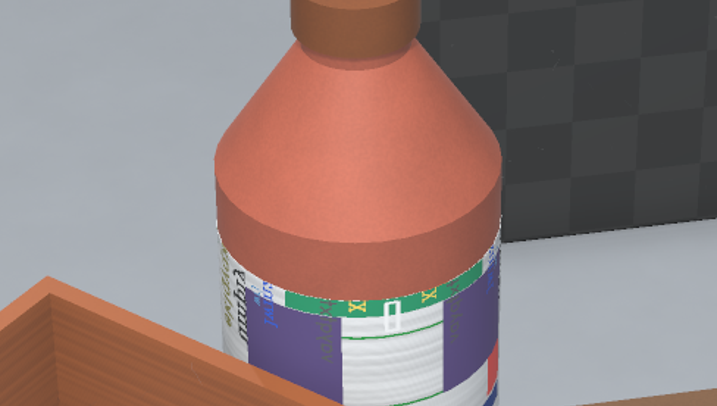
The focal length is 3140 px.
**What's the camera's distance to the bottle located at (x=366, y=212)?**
71.8 centimetres.

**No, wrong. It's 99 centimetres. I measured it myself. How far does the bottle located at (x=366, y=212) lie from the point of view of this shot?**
99 centimetres from the camera.

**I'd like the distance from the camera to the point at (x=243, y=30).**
350.2 centimetres.

